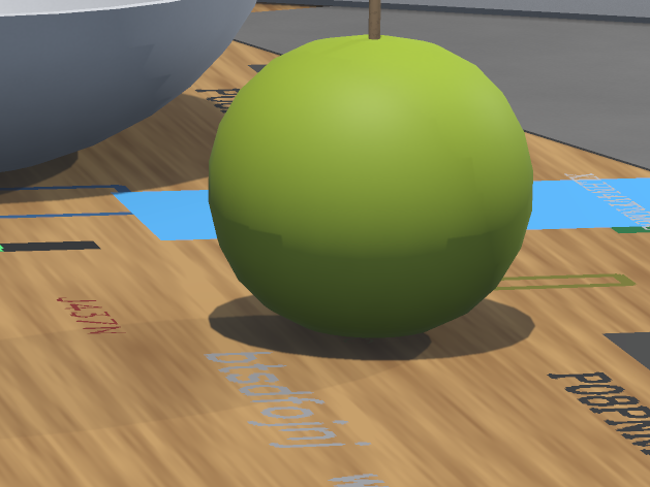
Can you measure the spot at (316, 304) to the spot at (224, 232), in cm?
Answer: around 2.6 cm
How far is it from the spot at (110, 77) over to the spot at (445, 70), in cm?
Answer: around 16.5 cm
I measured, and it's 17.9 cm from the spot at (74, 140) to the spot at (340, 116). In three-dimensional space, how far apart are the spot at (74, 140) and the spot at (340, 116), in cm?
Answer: 17.9 cm
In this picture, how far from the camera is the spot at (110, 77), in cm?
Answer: around 118.9 cm
